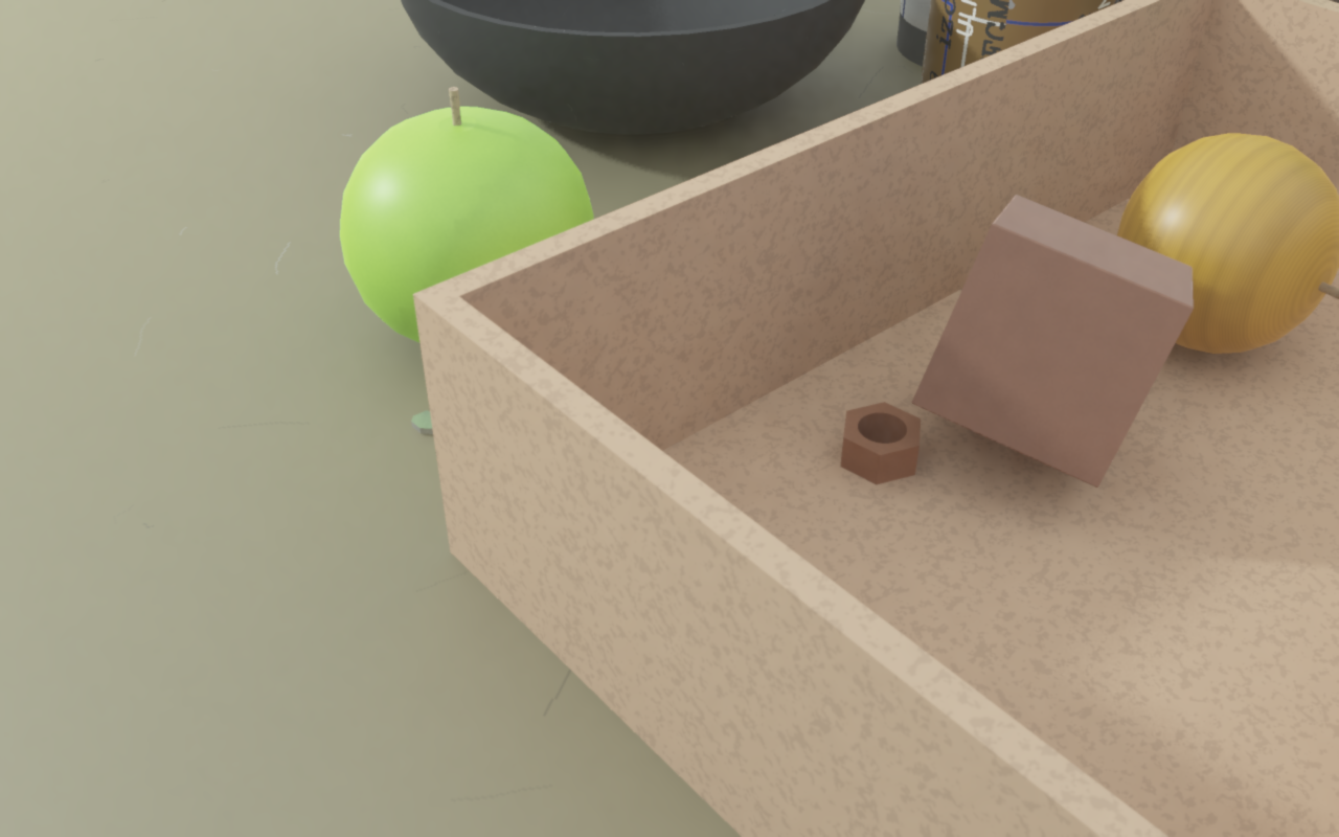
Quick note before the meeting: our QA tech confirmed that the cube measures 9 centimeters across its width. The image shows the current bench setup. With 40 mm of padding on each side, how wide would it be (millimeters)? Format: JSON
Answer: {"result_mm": 170}
